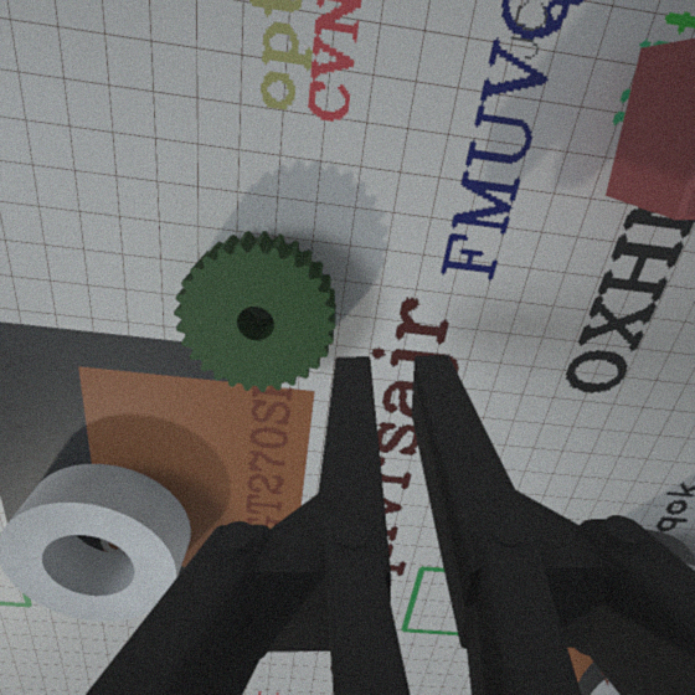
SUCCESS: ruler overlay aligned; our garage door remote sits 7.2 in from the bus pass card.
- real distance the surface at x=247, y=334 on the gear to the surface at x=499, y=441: 3.9 in
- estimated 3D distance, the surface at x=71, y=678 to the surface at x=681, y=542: 11.3 in
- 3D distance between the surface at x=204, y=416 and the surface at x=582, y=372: 5.1 in
